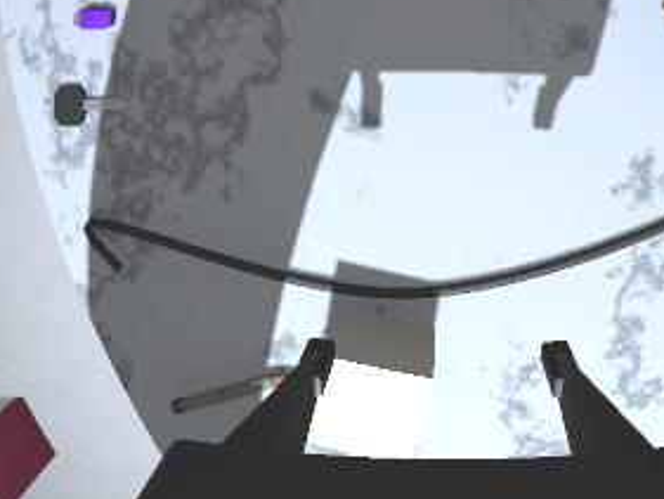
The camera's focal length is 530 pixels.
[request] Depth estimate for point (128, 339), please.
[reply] Roughly 329 mm from the viewpoint.
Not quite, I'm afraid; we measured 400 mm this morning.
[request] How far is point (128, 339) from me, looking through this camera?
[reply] Using the given value, 400 mm.
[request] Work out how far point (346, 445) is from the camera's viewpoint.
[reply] 311 mm.
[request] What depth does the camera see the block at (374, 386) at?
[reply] It's 293 mm away.
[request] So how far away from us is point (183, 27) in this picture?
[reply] The camera is 315 mm from point (183, 27).
